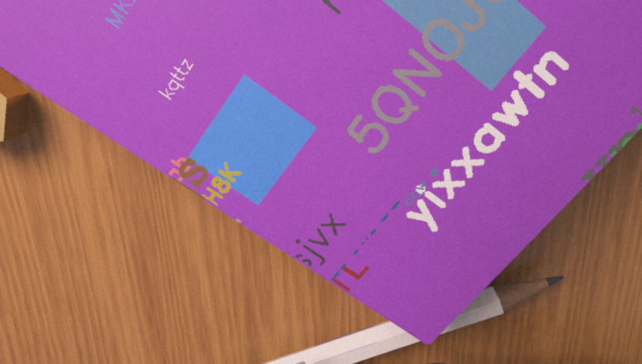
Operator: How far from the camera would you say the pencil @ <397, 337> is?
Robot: Looks like 142 millimeters.
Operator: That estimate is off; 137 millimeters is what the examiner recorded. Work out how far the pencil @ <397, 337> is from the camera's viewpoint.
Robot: 137 millimeters.
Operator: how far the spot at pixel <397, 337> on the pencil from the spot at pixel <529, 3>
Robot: It comes to 94 millimeters.
